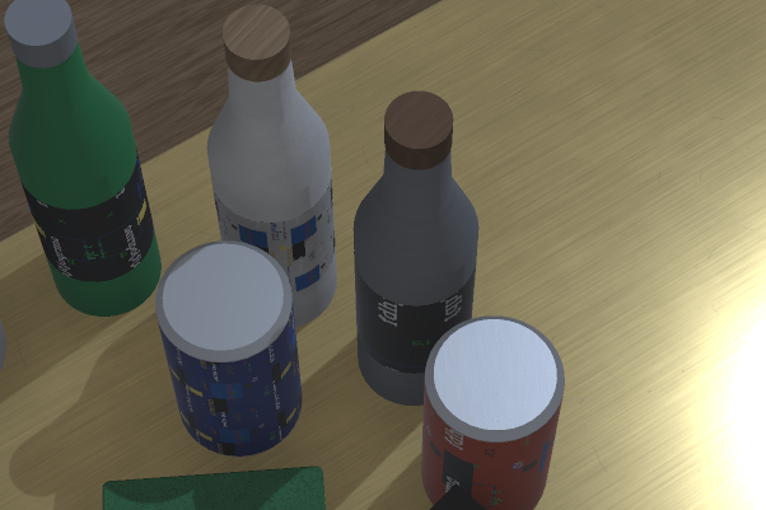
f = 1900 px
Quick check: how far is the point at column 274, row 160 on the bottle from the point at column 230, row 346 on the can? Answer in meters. Approx. 0.09m.
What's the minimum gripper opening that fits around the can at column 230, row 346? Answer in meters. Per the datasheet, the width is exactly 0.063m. 0.063m.
